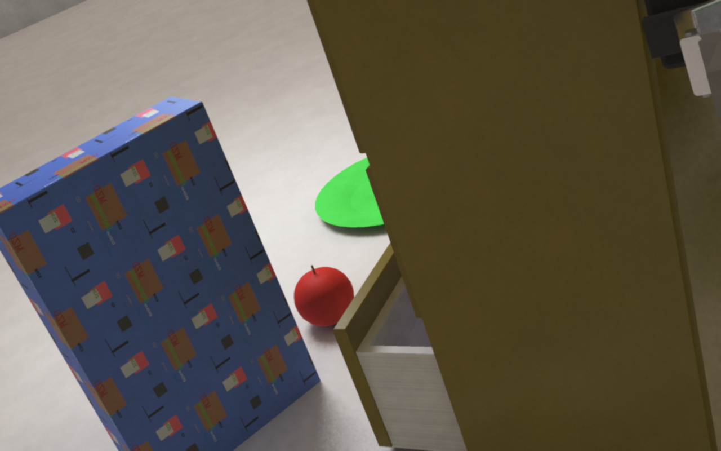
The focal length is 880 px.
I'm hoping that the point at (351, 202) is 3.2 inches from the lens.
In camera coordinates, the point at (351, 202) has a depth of 45.9 inches.
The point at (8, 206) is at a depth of 25.2 inches.
